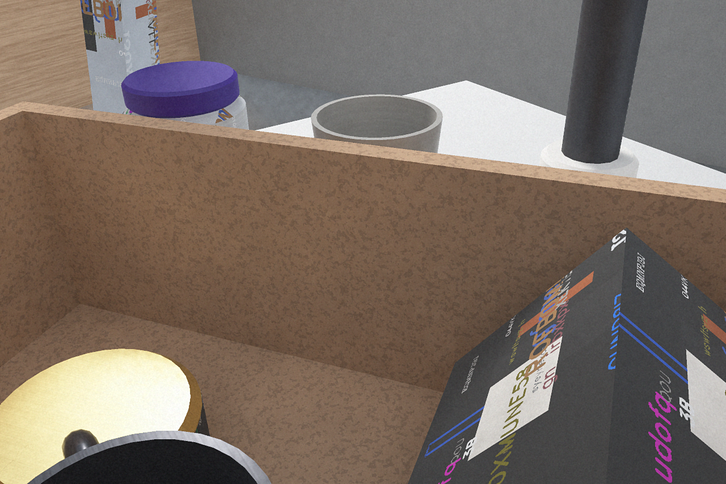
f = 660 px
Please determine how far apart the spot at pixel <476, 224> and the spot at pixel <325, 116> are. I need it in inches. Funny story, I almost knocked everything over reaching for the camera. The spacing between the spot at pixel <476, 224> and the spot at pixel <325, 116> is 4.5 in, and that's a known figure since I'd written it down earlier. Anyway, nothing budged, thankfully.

4.5 in

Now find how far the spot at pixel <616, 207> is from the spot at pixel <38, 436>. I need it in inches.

7.8 in

